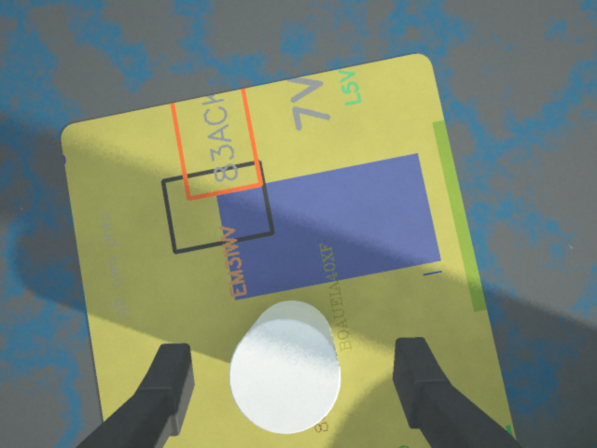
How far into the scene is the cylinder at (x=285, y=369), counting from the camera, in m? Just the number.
0.177
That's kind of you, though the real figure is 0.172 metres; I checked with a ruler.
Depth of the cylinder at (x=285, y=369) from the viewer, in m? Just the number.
0.172
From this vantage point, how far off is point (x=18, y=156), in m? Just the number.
0.253
